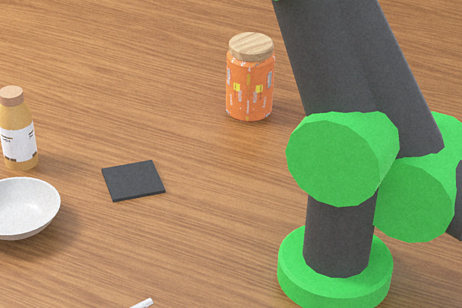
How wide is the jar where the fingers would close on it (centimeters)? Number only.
6.4

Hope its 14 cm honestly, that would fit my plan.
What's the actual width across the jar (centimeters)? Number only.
6.4

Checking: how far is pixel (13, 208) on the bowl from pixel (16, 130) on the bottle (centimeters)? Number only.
10.2

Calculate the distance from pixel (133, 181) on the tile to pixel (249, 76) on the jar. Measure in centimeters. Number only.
21.9

